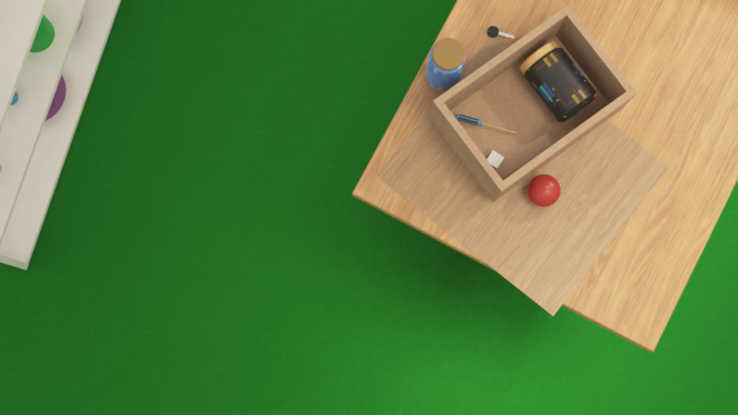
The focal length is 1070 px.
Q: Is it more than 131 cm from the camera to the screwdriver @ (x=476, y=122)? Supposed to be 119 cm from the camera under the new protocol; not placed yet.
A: yep
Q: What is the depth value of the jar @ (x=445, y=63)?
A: 187 cm
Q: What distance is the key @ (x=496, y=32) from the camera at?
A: 202 cm
